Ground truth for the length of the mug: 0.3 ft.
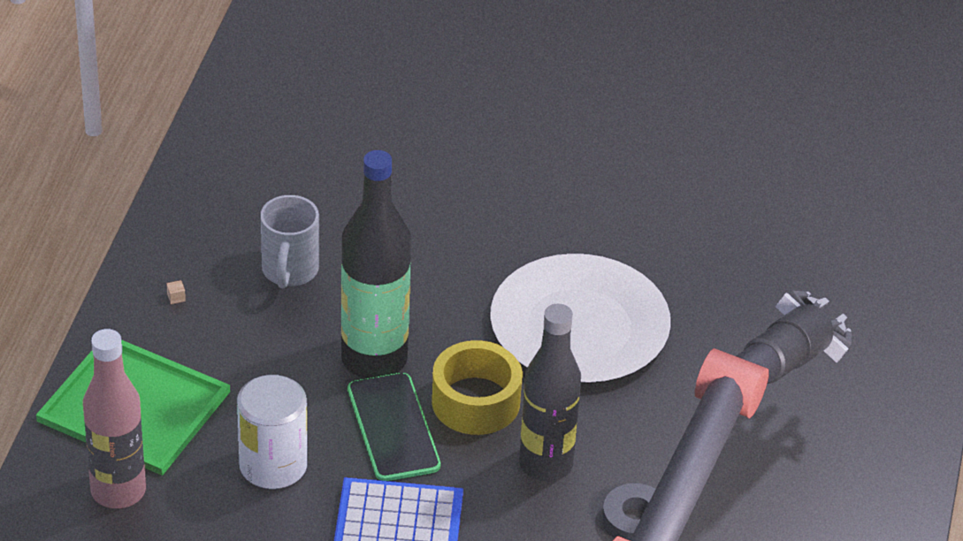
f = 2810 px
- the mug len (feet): 0.3
